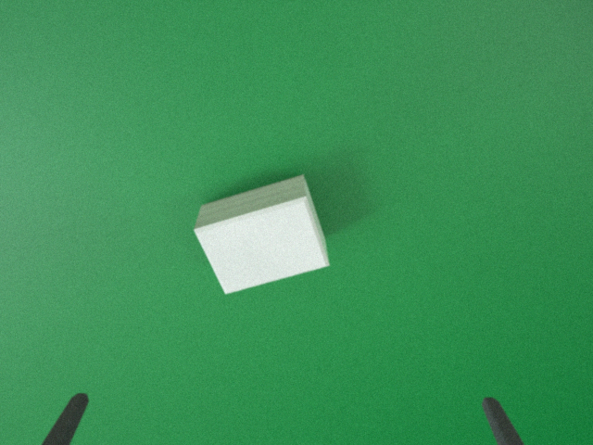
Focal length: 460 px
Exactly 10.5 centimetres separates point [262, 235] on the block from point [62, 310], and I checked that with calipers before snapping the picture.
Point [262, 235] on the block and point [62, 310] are 10.5 centimetres apart.
